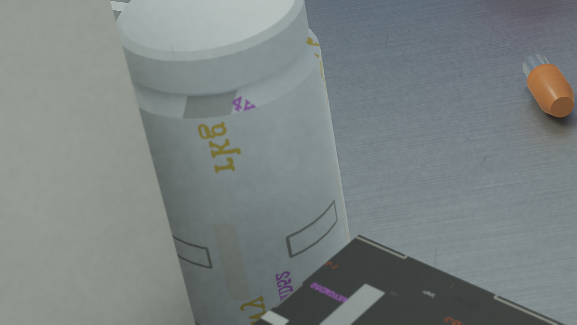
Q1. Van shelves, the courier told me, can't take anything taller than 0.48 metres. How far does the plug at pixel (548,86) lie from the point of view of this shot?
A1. roughly 0.504 metres

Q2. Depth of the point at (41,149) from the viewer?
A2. roughly 0.309 metres

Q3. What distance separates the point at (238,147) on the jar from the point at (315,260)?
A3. roughly 0.055 metres

